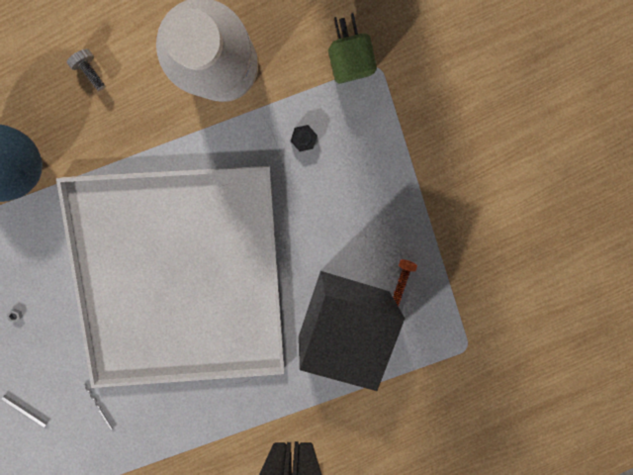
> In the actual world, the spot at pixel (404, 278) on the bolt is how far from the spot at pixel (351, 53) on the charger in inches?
7.3 inches
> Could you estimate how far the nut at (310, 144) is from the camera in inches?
15.5 inches
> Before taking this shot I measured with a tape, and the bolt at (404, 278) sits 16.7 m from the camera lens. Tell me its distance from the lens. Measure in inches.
I think there's been a mix-up: it looks like 16.7 inches, not 16.7 m.
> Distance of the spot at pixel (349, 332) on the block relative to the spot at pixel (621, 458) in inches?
13 inches
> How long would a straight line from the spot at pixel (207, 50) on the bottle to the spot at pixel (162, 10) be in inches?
5.5 inches
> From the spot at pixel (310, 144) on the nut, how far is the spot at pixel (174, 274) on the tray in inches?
6.2 inches
